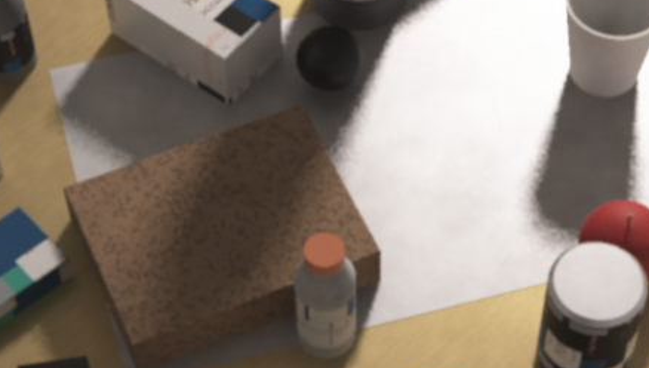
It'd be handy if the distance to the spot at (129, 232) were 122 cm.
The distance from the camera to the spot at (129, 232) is 143 cm.
